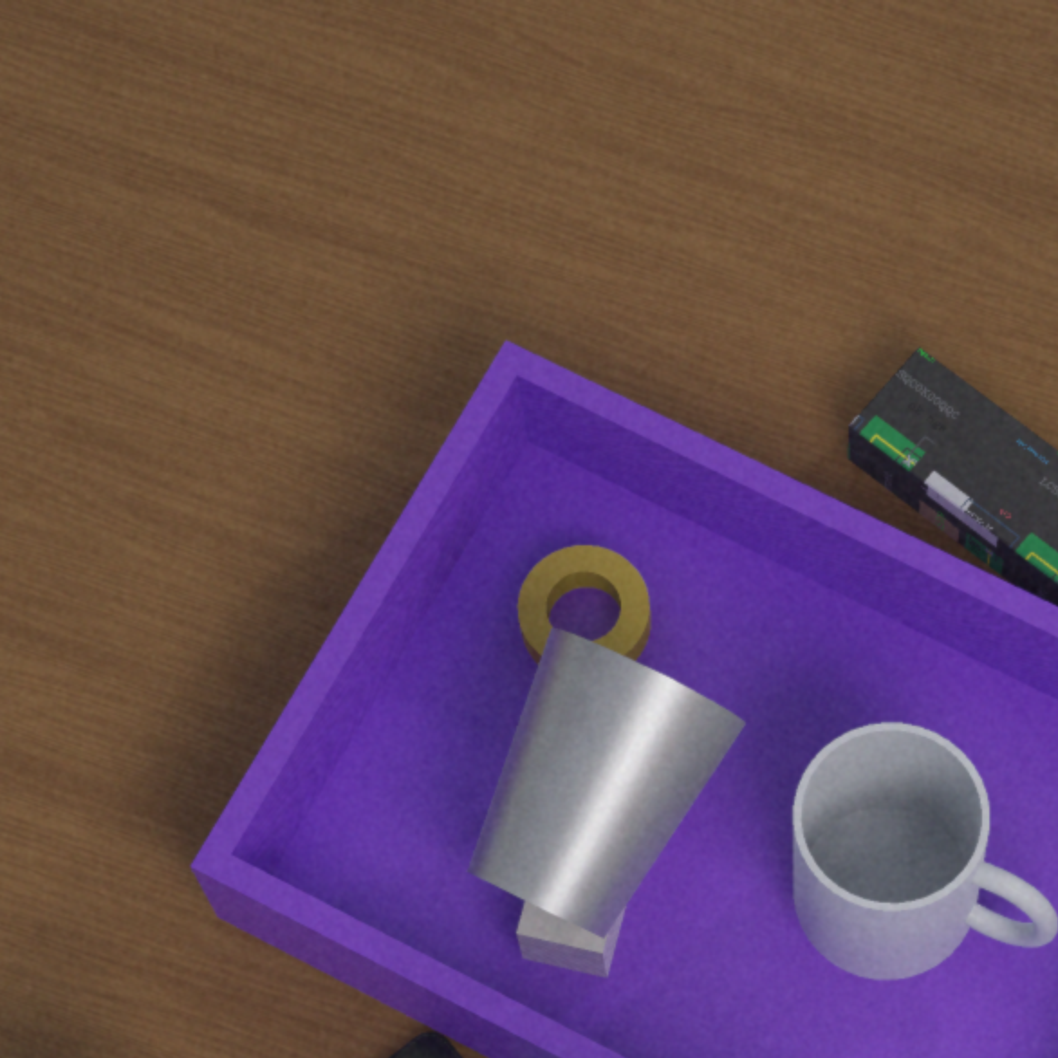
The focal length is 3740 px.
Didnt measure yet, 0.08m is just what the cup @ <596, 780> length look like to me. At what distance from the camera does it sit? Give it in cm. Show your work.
Physical size: about 10.2 cm
Opposite edges: (535, 903), (651, 670)
Size in the image = sqrt((651 - 535)^2 + (903 - 670)^2) = 260 px
Depth = focal length * physical size / size in the image = 3740 * 10.2 / 260 = 146.7 cm
